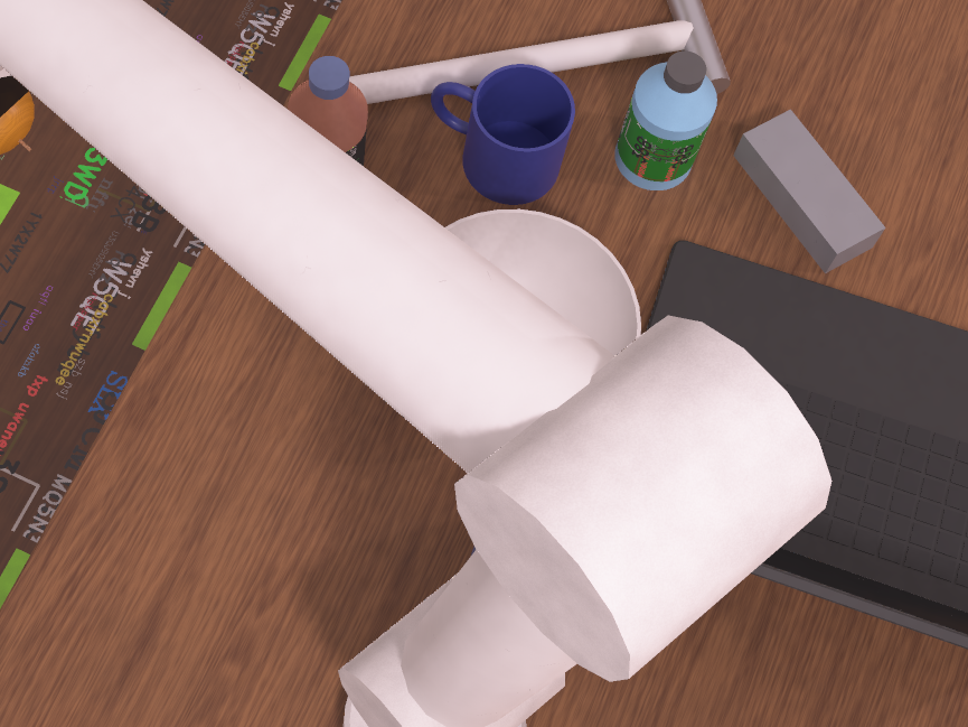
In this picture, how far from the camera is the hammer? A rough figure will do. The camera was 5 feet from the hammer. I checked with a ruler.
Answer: The depth is 5 feet.
